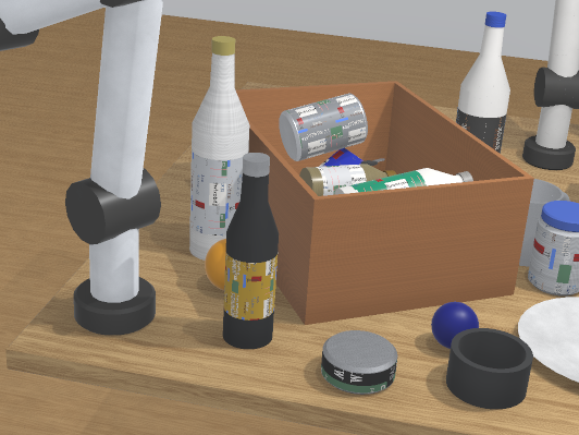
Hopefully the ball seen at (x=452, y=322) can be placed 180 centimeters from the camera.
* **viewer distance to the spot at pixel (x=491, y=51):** 149.8 centimeters
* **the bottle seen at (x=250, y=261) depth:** 112.4 centimeters
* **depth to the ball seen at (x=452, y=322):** 117 centimeters
